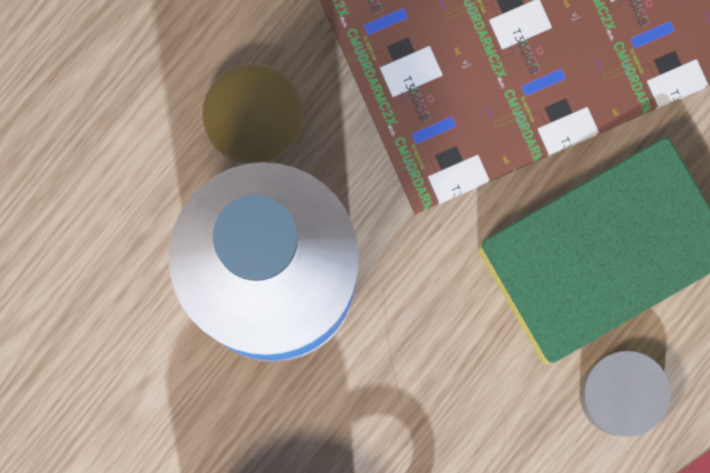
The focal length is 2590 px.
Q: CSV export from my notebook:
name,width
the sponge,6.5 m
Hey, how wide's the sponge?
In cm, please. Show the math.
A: 6.5 m can't be right, so I'll go by the picture.
Distance from the camera ~ 118.7 cm
Endpoints: (571, 189), (641, 311)
Size in pixels = sqrt((641 - 571)**2 + (311 - 189)**2) = 141 px
Actual size = distance from the camera * size in pixels / focal length = 118.7 * 141 / 2590 = 6.5 cm
